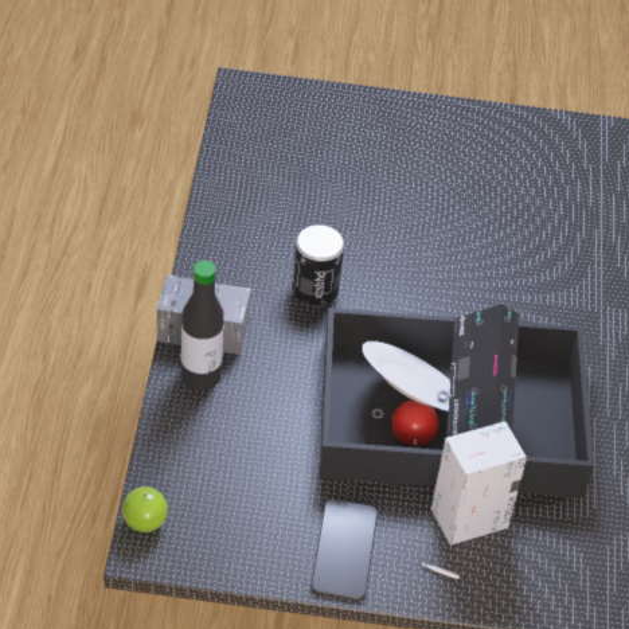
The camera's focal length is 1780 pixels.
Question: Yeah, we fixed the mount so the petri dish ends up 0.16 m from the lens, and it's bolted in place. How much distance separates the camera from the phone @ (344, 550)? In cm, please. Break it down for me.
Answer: Actual size: about 7.6 cm
Endpoints: (317, 545), (371, 554)
Apparent size = sqrt((371 - 317)^2 + (554 - 545)^2) = 55 px
Distance = focal length * actual size / apparent size = 1780 * 7.6 / 55 = 246.0 cm
